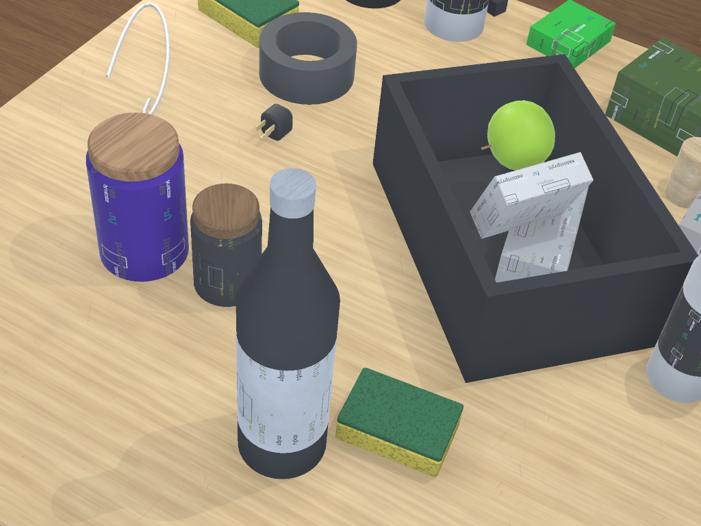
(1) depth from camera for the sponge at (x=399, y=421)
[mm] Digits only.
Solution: 899
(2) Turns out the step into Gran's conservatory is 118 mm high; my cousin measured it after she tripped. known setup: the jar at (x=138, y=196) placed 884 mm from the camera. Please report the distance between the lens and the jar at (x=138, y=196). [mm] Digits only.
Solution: 884
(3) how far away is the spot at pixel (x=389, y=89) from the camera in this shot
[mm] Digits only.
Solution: 1002
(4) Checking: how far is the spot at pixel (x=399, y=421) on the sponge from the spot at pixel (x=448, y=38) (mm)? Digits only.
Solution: 564
